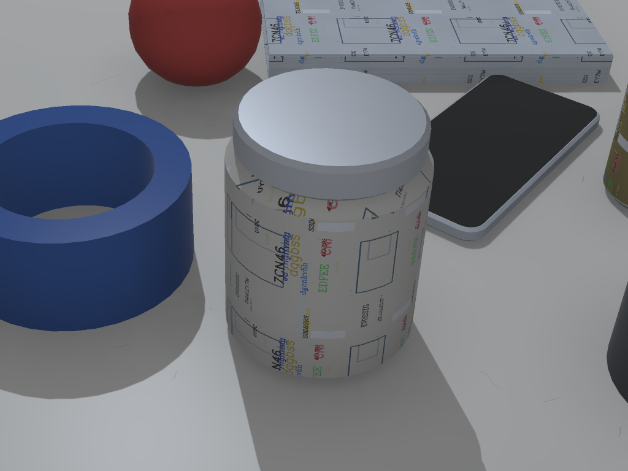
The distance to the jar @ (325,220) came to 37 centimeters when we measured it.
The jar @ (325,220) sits 37 centimeters from the camera.
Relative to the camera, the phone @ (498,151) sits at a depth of 55.6 centimeters.
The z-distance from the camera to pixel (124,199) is 50.7 centimeters.
